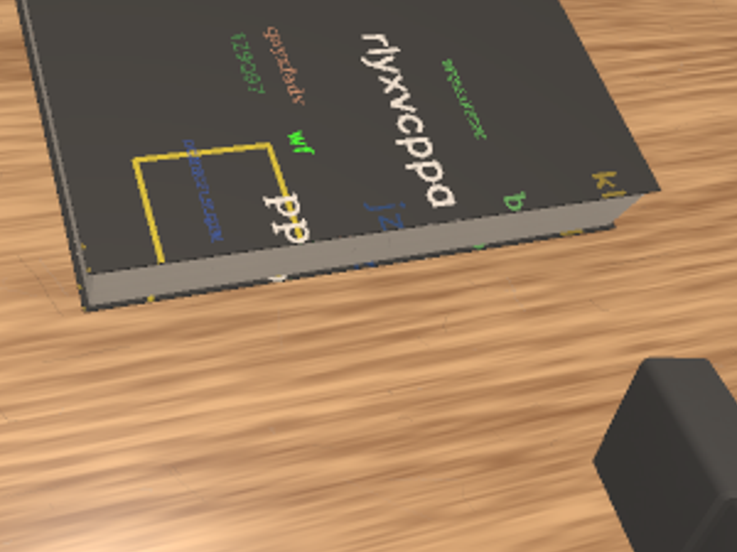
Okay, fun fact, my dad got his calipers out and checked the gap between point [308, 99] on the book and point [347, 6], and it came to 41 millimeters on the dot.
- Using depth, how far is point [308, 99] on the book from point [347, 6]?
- 41 millimeters
